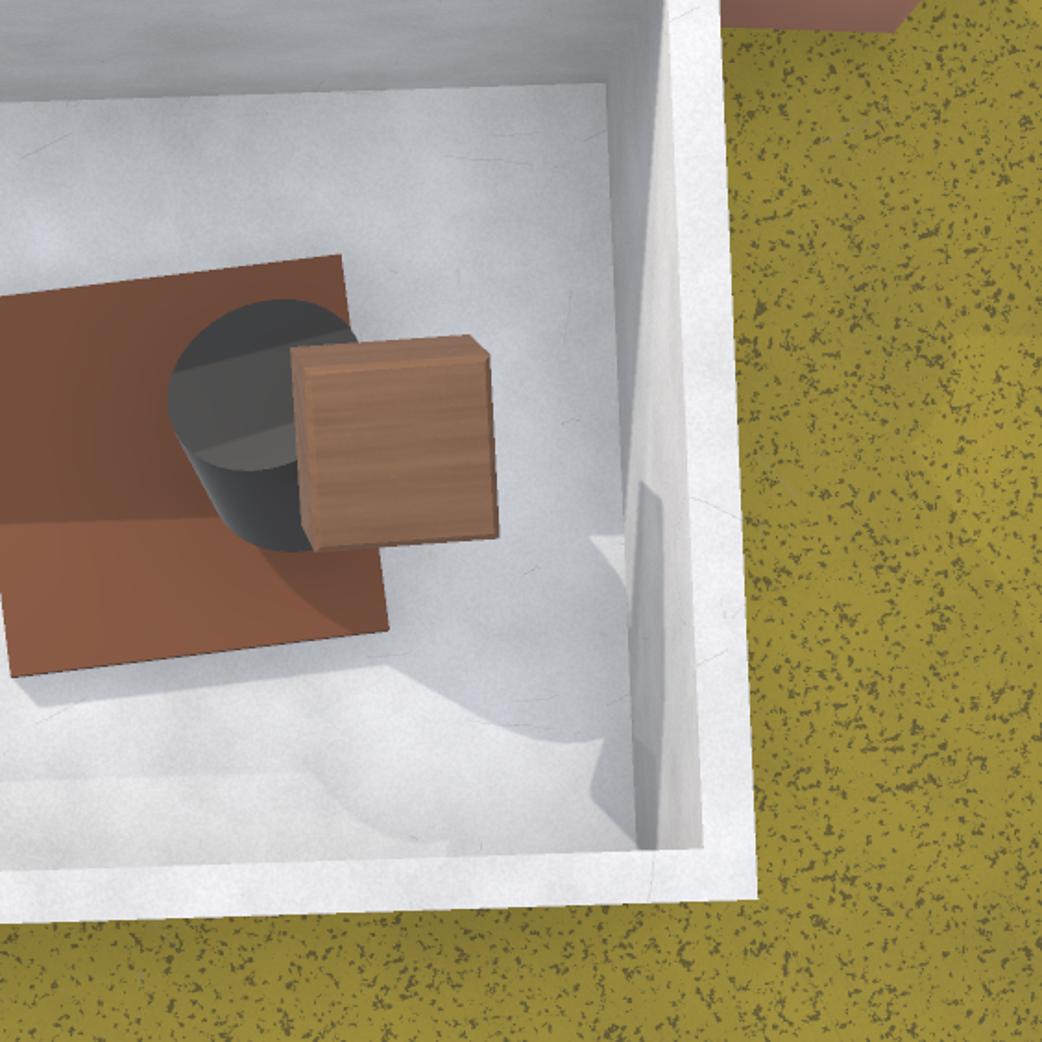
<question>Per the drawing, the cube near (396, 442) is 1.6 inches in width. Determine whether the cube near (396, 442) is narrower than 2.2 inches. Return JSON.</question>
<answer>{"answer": true}</answer>
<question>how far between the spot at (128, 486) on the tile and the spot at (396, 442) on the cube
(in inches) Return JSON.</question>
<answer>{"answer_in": 4.3}</answer>
